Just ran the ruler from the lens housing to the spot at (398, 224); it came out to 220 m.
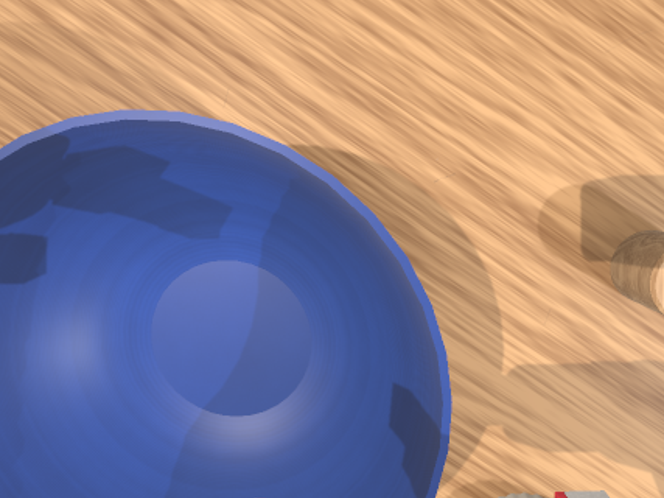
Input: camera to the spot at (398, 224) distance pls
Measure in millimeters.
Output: About 223 mm, going by the photo. Is 220 m a typo?
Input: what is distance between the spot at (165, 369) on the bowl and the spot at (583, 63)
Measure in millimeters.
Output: Somewhere around 244 mm.
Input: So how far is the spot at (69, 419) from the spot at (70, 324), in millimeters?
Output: 44 mm or so.
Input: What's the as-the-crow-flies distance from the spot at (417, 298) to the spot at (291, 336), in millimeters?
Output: It comes to 98 mm.
